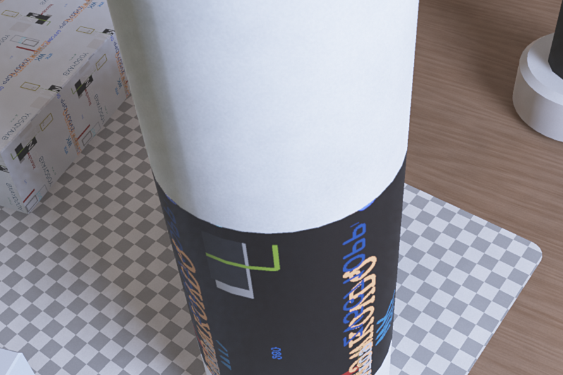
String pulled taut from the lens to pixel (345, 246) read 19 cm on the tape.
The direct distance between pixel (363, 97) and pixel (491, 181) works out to 21 cm.
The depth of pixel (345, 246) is 19 cm.
